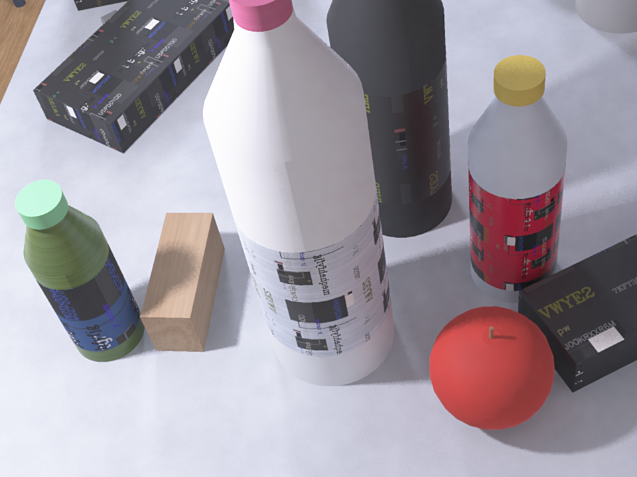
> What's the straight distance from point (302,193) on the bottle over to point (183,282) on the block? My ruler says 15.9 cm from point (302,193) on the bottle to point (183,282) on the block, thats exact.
15.9 cm
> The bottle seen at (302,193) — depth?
42.6 cm
